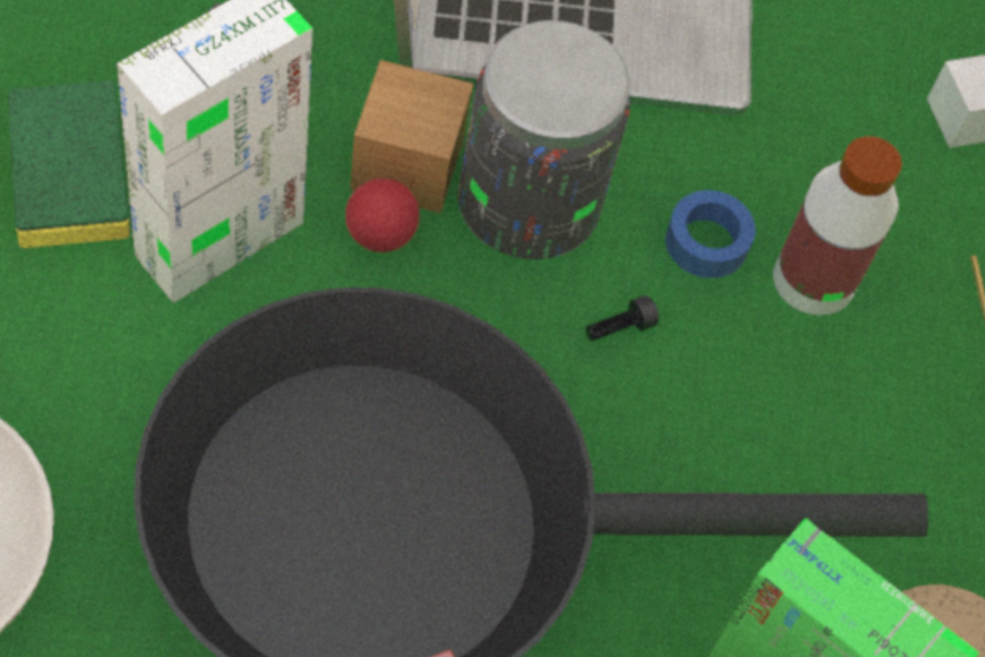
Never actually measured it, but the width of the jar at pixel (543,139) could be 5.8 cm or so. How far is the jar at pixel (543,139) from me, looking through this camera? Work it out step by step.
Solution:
Actual span ≈ 8.1 cm
Endpoints: (471, 119), (615, 160)
Span in pixels = √((615 − 471)² + (160 − 119)²) = 150 px
Focal length ≈ 1940 px
Distance = focal length × actual span / span in pixels = 1940 × 8.1 / 150 = 104.8 cm
